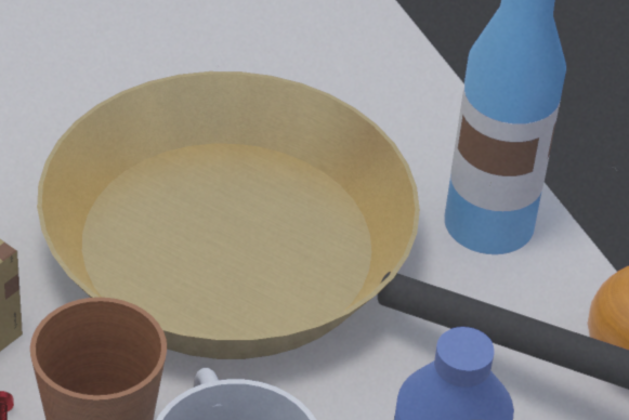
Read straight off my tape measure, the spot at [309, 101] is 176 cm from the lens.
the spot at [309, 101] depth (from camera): 176 cm
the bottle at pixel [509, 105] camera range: 160 cm
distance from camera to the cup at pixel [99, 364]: 152 cm
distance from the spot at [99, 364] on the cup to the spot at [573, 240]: 44 cm
